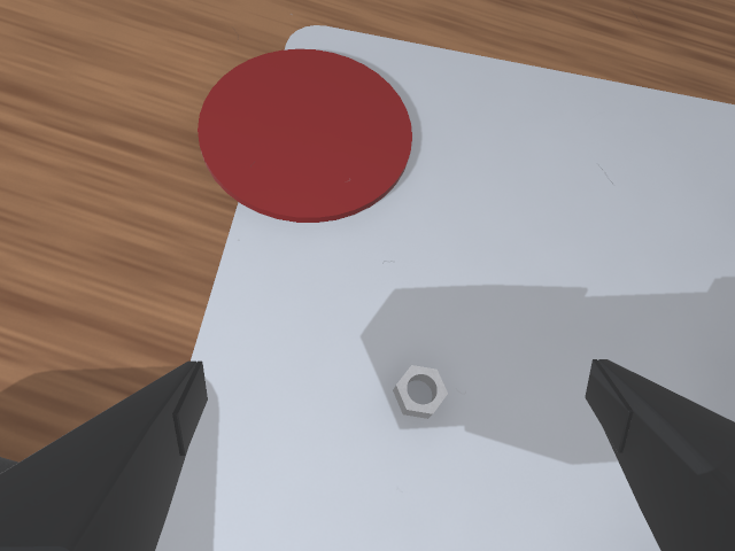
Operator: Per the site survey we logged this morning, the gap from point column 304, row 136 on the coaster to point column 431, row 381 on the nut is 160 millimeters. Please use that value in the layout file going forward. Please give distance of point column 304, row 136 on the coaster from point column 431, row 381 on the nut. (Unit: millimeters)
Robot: 160 millimeters
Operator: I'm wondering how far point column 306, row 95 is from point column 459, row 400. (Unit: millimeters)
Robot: 201 millimeters
